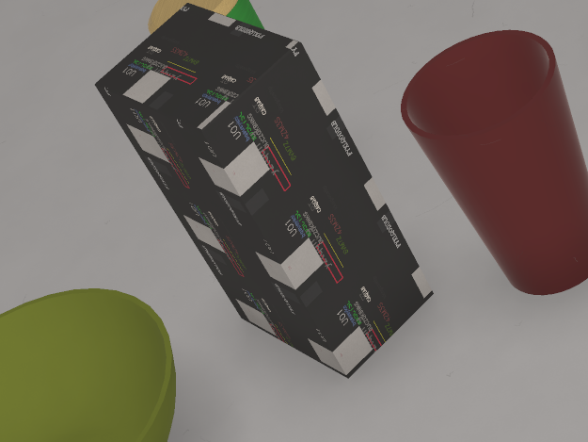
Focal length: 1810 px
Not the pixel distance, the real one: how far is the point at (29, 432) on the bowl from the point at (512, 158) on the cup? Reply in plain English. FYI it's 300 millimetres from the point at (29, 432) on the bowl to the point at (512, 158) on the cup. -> I get 300 millimetres.
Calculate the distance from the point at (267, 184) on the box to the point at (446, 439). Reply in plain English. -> 140 millimetres
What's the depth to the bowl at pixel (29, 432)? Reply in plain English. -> 923 millimetres.
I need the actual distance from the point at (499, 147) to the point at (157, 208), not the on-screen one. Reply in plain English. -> I get 305 millimetres.
